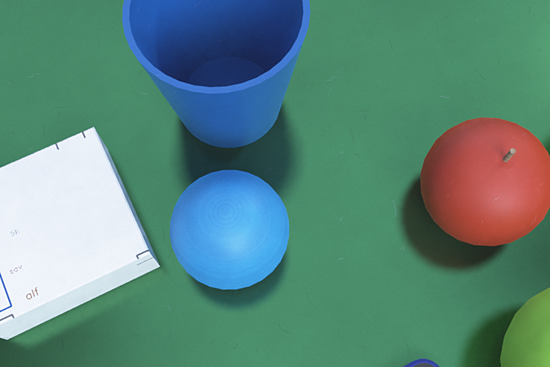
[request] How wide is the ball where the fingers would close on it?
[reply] 55 millimetres
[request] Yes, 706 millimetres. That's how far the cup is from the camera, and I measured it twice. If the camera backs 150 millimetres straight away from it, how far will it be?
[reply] 856 millimetres
